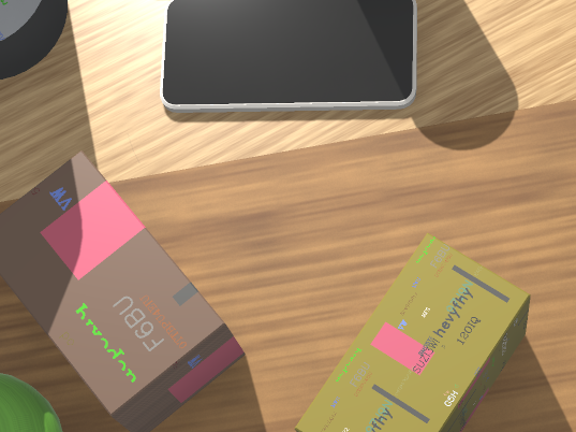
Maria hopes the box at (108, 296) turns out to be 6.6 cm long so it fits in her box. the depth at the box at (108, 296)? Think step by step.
Physical span ~ 13.6 cm
Opposite edges: (27, 193), (190, 398)
Span in the image = sqrt((190 - 27)**2 + (398 - 193)**2) = 262 px
Focal length ~ 1390 px
Distance from the camera = focal length * physical span / span in the image = 1390 * 13.6 / 262 = 72.2 cm
